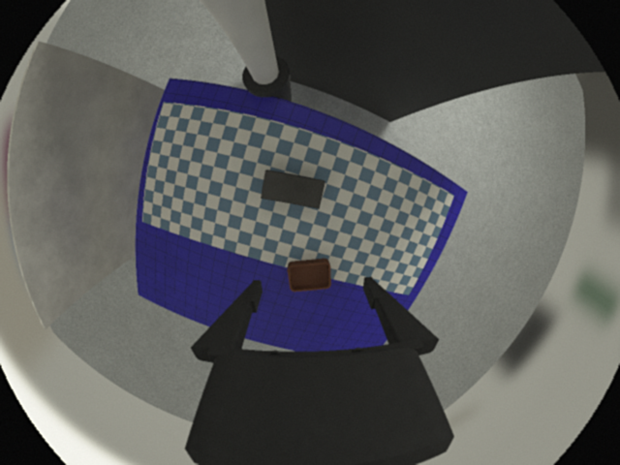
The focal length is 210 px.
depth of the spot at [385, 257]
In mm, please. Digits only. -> 453
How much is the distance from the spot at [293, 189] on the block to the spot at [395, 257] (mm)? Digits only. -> 280
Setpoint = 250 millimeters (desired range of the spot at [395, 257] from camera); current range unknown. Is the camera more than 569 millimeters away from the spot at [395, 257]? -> Nope.
